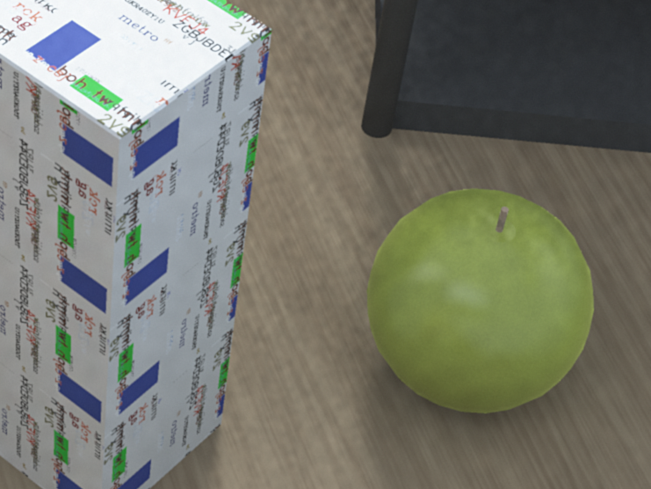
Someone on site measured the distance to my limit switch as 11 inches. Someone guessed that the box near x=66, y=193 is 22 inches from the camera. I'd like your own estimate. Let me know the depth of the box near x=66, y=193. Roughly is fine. 20 inches
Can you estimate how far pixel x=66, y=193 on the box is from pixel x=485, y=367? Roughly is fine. 7 inches
